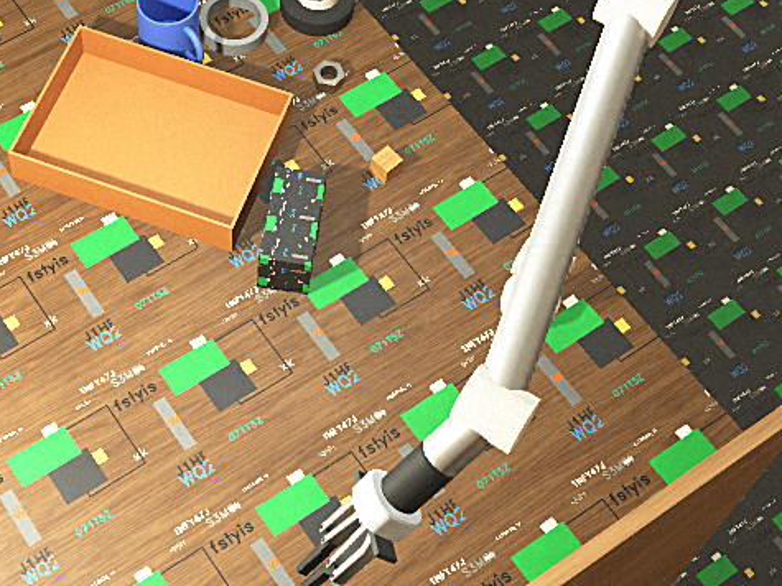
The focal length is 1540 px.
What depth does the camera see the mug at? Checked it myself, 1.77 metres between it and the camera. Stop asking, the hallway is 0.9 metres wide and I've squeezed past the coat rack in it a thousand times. 1.77 metres, going by the figure you gave.
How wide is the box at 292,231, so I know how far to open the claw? 0.05 metres wide.
